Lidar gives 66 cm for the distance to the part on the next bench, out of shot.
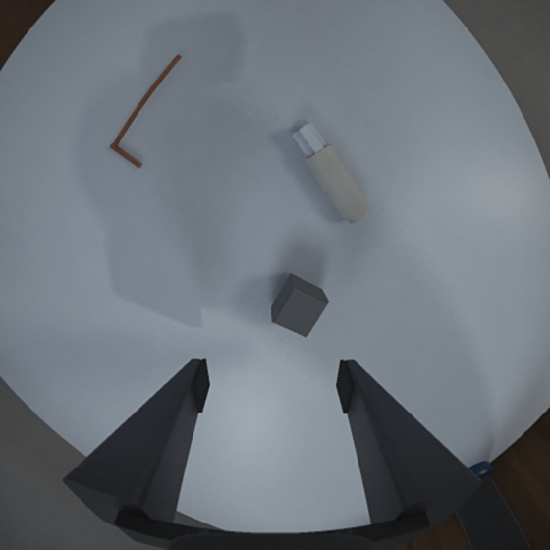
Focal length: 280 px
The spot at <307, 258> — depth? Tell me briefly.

Estimated at 15.6 cm.

